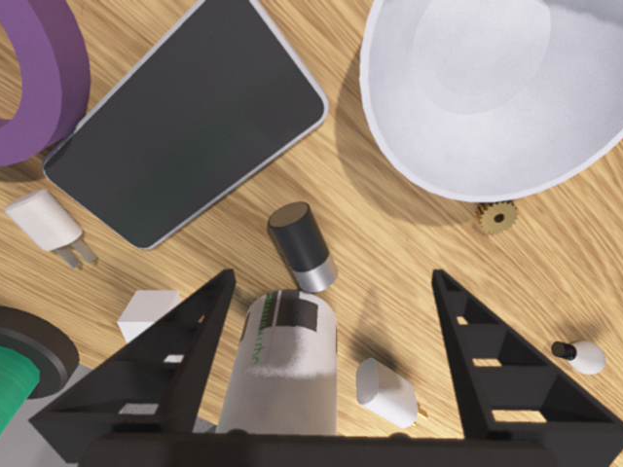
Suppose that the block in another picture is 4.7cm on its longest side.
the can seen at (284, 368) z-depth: 20.7cm
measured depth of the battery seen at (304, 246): 21.2cm
